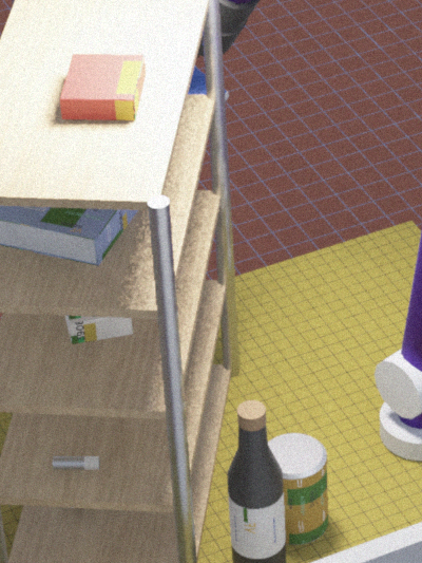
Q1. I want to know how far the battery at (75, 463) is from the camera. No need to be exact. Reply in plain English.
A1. It's about 2.3 m away.

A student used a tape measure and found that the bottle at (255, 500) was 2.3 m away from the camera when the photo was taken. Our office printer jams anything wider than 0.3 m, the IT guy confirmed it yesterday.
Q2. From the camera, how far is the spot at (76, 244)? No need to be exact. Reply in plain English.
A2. It's 2.2 m away.

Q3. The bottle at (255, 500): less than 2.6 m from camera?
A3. Yes.

